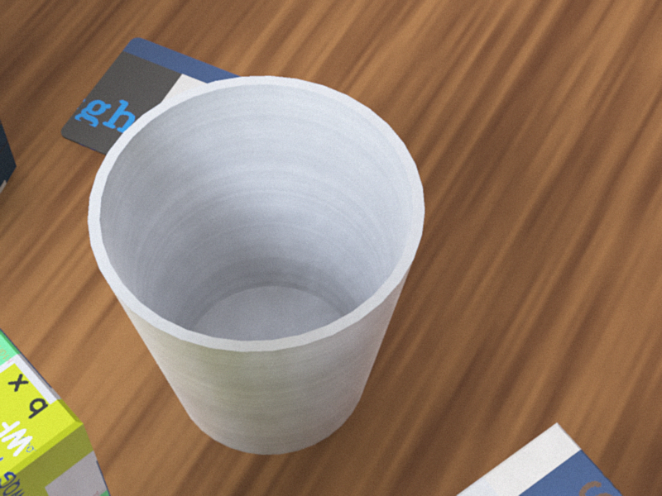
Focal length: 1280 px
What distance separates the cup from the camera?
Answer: 16.3in
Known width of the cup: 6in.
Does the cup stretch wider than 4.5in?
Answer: yes
